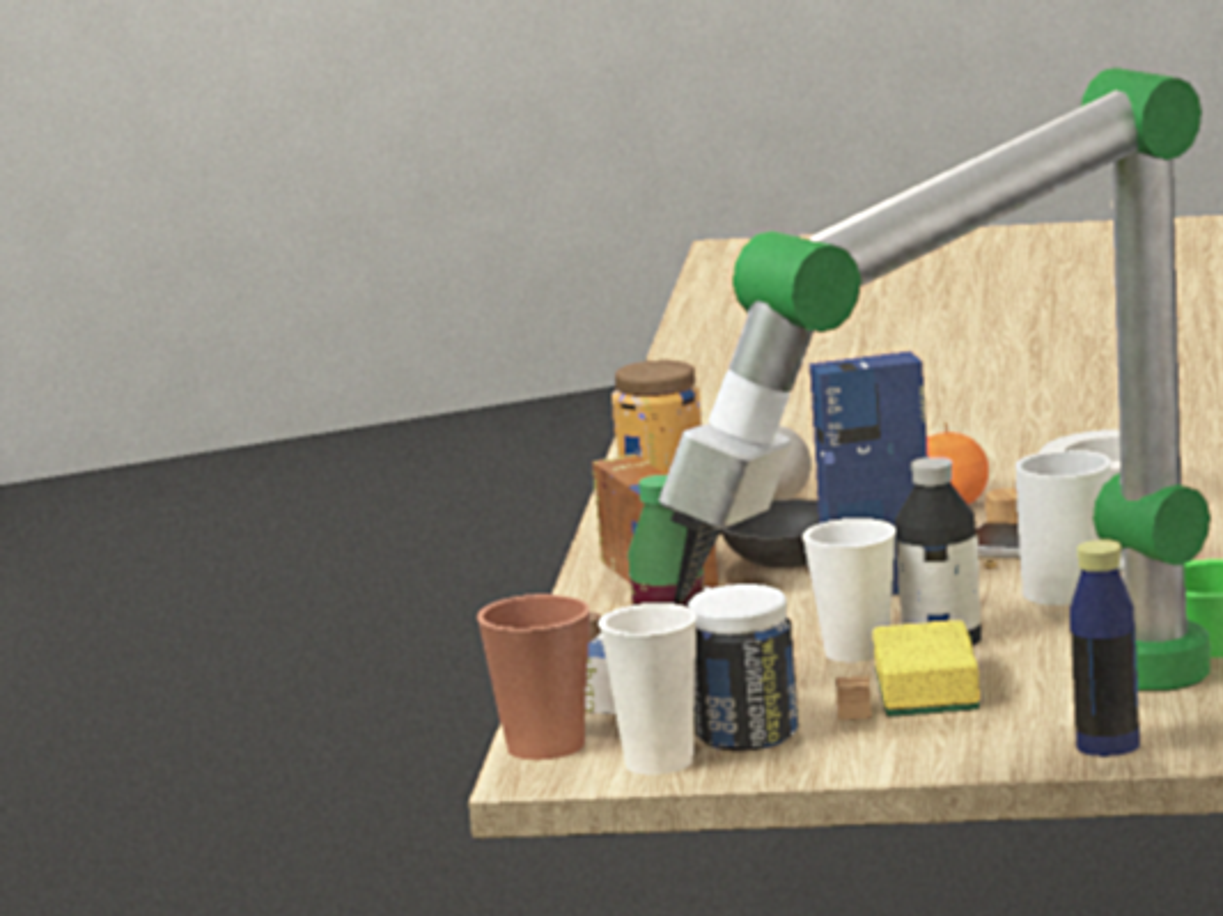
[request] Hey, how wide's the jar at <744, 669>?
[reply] 0.07 m
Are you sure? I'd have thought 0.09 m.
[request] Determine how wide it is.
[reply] 0.07 m
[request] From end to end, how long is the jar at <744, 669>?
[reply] 0.12 m
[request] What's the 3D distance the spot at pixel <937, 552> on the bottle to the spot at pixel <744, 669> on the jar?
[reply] 0.25 m
